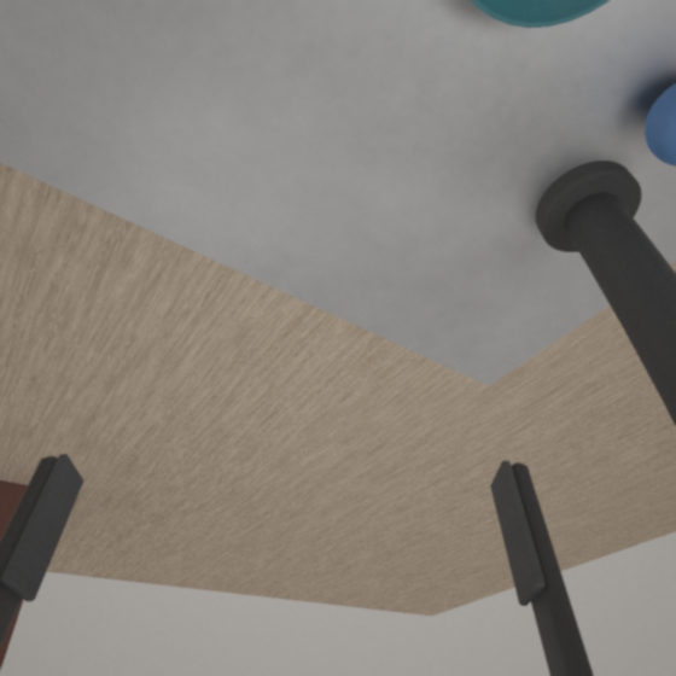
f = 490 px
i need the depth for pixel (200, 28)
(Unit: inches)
13.4 inches
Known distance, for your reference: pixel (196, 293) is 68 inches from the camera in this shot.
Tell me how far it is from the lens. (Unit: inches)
68 inches
